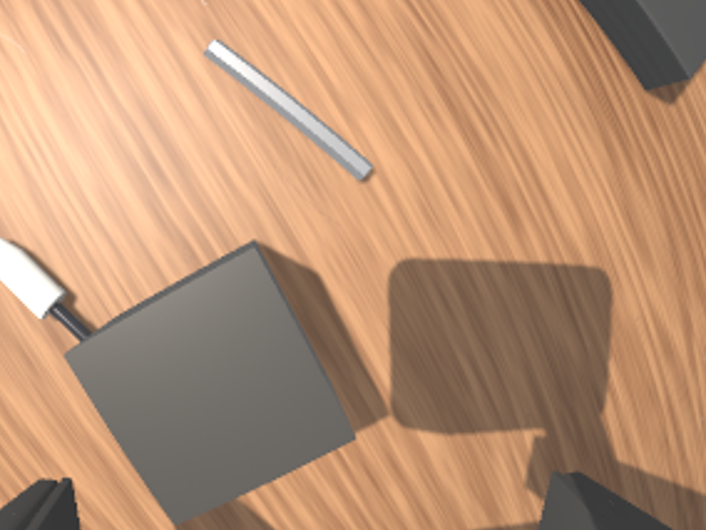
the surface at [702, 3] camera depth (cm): 13.3
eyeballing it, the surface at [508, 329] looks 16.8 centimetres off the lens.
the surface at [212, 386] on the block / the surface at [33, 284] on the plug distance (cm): 6.2
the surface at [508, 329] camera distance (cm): 15.3
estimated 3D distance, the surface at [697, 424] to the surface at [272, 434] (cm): 17.2
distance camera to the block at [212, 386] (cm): 9.6
